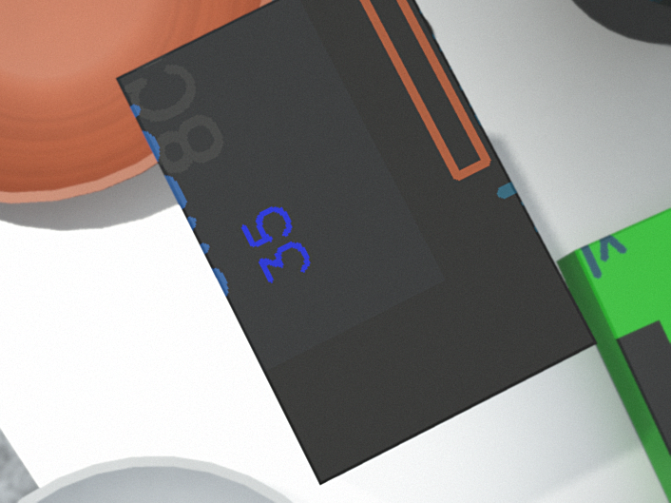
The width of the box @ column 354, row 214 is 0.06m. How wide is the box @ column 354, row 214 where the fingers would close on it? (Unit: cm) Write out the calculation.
Actual size: about 6.0 cm (from the question)
Answer: 6.0 cm
